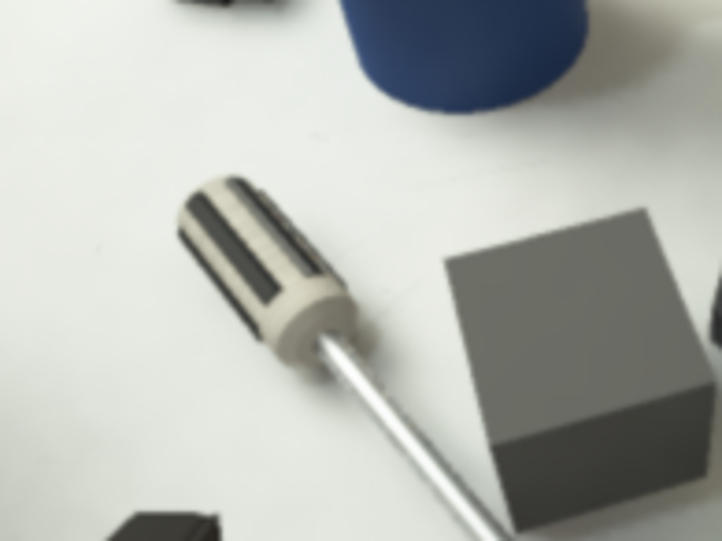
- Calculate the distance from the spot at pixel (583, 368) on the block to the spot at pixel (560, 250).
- 1.1 inches
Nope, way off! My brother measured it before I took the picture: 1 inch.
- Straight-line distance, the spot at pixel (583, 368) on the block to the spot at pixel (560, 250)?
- 1 inch
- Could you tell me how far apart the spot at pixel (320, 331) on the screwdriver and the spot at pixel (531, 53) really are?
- 3.5 inches
